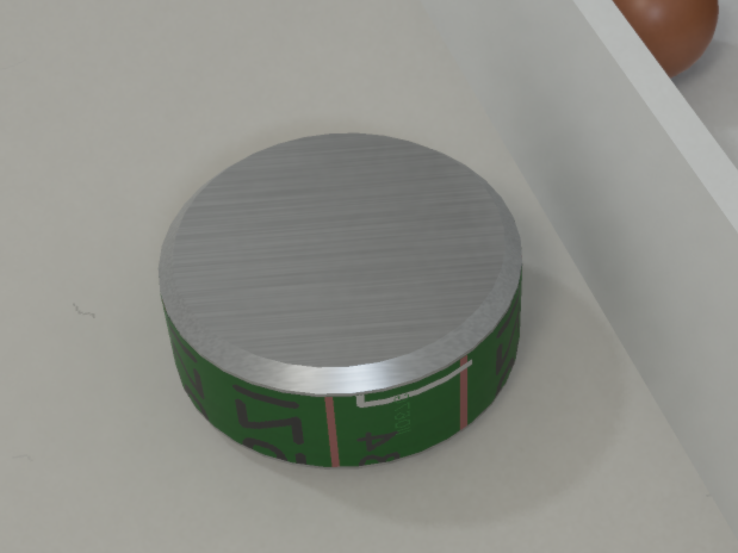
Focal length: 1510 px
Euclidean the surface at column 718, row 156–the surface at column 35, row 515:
17.1 cm
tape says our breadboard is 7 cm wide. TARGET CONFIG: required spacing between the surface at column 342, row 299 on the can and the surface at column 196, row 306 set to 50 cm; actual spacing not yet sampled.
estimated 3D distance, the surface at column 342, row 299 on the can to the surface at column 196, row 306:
3.3 cm
